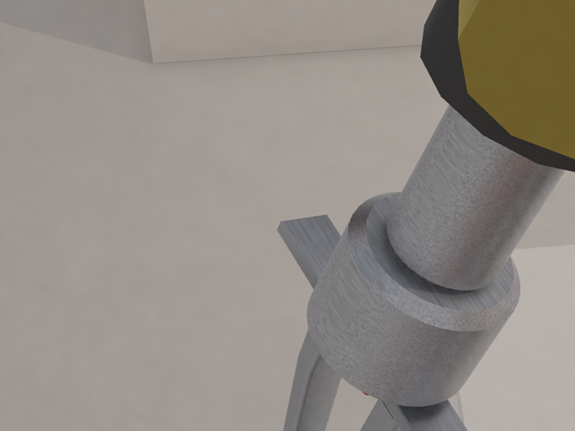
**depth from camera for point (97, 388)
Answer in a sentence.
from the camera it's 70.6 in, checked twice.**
The camera is 70.6 in from point (97, 388).

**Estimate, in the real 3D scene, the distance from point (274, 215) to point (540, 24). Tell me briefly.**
Straight line: 63.1 in.

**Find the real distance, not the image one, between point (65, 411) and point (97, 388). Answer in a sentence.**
It comes to 2.1 in.

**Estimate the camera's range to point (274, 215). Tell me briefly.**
76.1 in.

